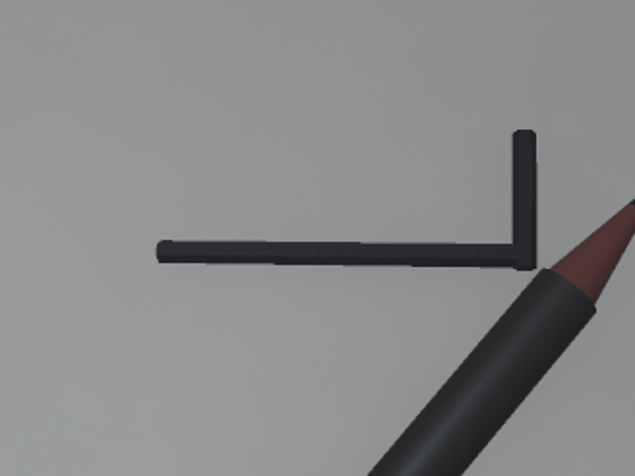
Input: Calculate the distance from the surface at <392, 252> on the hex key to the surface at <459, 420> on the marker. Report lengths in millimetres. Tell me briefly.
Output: Approximately 39 mm.
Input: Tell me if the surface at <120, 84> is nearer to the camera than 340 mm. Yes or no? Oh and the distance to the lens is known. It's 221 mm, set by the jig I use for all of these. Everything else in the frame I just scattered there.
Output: yes
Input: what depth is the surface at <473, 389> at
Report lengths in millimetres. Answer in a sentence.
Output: It's 172 mm away.
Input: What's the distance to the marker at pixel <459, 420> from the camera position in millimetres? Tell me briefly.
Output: Depth: 171 mm.
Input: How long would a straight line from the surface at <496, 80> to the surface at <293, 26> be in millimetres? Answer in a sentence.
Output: I get 49 mm.
